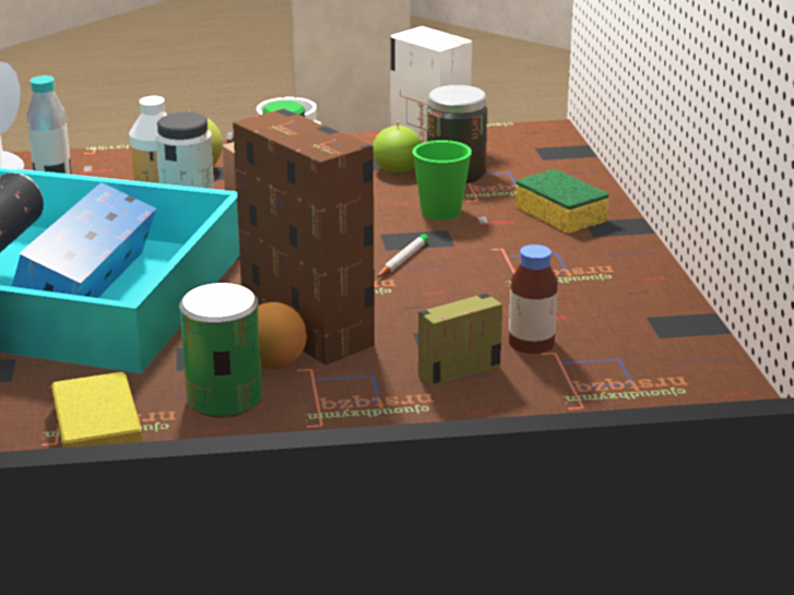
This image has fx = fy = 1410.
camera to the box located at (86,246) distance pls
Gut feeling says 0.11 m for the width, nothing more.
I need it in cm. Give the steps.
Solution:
True size ≈ 9.3 cm
Edge pixels: (57, 221), (115, 279)
Apparent size = √((115 − 57)² + (279 − 221)²) = 82 px
Depth = focal length × true size ÷ apparent size = 1410 × 9.3 ÷ 82 = 159.9 cm
